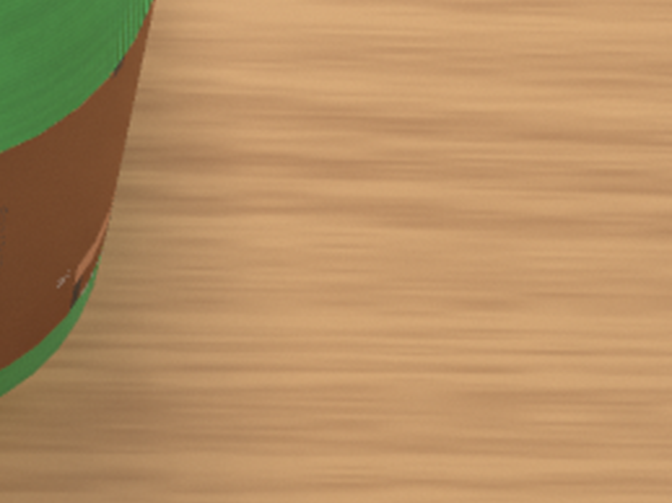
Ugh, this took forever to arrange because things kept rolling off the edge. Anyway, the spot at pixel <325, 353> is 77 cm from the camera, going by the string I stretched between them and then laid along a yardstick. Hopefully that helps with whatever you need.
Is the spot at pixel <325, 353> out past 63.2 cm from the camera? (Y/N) Y
